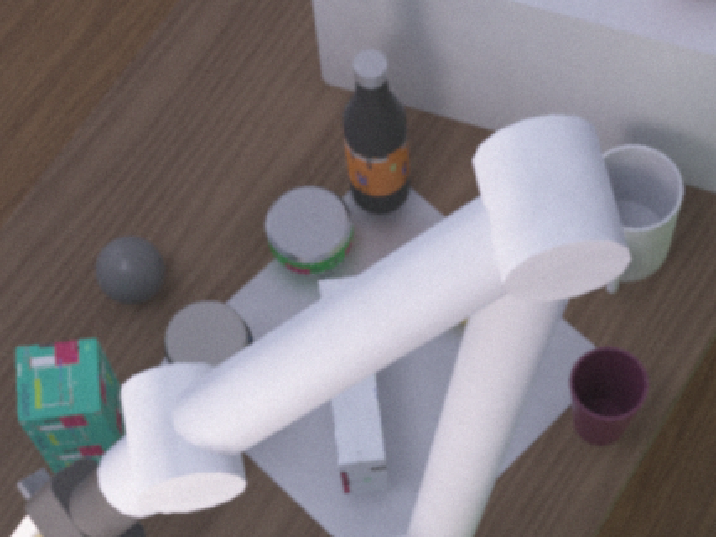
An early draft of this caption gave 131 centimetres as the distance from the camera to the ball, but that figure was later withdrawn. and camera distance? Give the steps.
Actual size: about 6.3 cm
Endpoints: (96, 271), (163, 271)
Size in the image = 163 - 96 = 67 px
Focal length: about 1690 px
Distance = focal length * actual size / size in the image = 1690 * 6.3 / 67 = 158.9 cm
